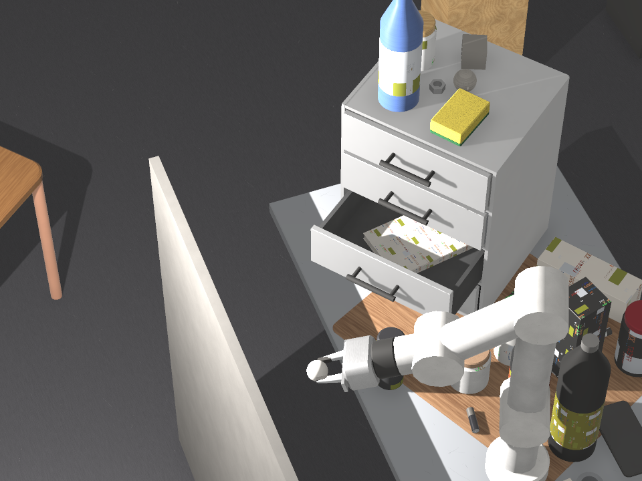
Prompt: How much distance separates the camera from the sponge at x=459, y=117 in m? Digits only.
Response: 3.28

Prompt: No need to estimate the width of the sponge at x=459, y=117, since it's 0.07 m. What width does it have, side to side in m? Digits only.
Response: 0.07

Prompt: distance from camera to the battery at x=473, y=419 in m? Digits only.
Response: 3.34

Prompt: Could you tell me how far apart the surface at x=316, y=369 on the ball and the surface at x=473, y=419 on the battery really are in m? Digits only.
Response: 0.39

